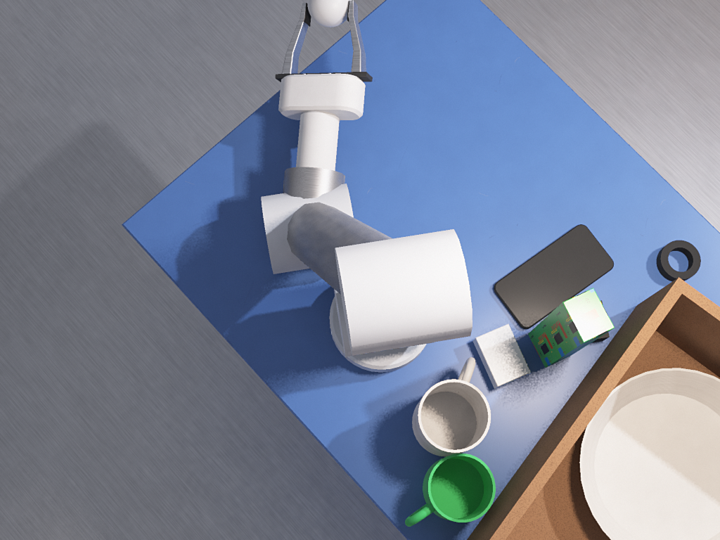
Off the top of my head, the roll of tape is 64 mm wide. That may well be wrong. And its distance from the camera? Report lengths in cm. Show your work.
Actual span ~ 5.7 cm
Endpoints: (661, 274), (696, 248)
Span in the image = sqrt((696 - 661)**2 + (274 - 248)**2) = 44 px
Focal length ~ 1030 px
Depth = focal length * actual span / span in the image = 1030 * 5.7 / 44 = 133.4 cm
